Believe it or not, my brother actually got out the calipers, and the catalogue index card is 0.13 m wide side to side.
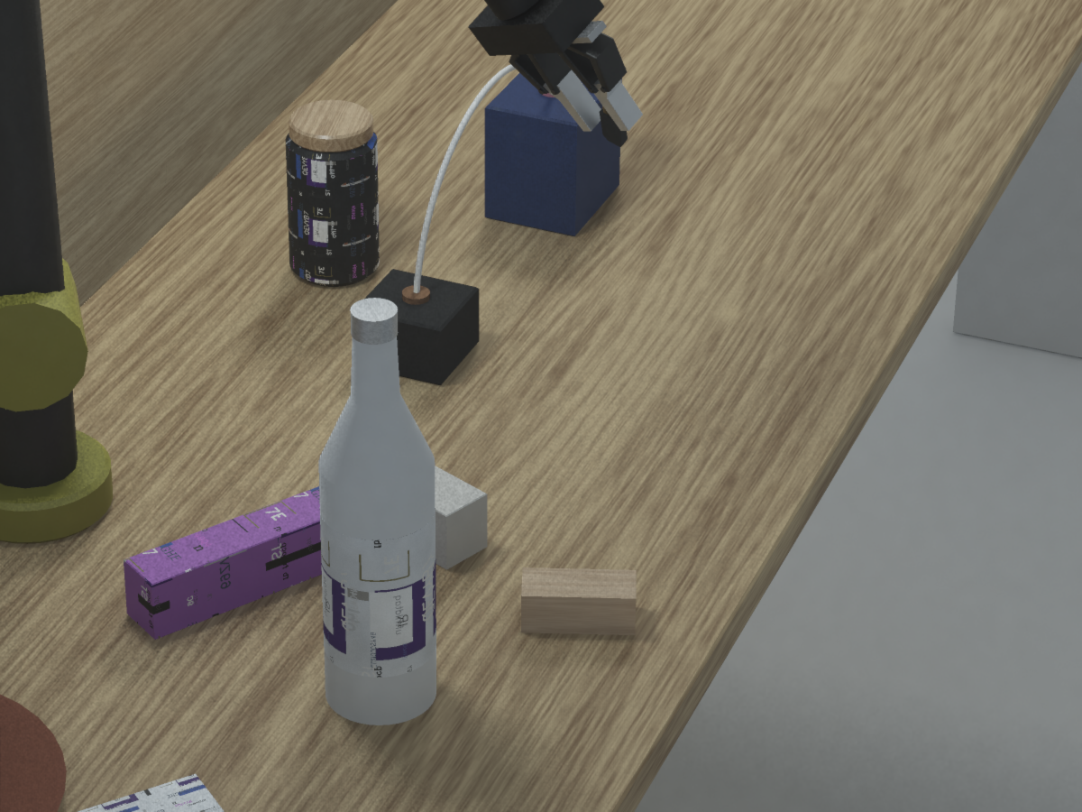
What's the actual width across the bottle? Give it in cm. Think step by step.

Depth ≈ 219.2 cm
Opposite edges: (320, 513), (435, 510)
Size in pixels = √((435 − 320)² + (513 − 510)²) = 115 px
Focal length ≈ 3350 px
Real size = depth × size in pixels / focal length = 219.2 × 115 / 3350 = 7.5 cm
